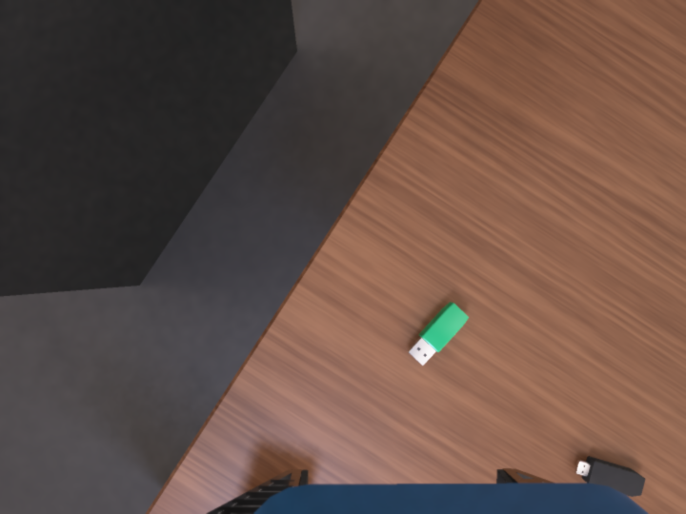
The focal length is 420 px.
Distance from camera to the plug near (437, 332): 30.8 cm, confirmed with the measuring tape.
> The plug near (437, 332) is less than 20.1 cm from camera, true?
nope
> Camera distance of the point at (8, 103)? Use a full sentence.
The z-distance from the camera to the point at (8, 103) is 43.2 cm.
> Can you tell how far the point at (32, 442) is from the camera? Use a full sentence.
Relative to the camera, the point at (32, 442) sits at a depth of 102.3 cm.
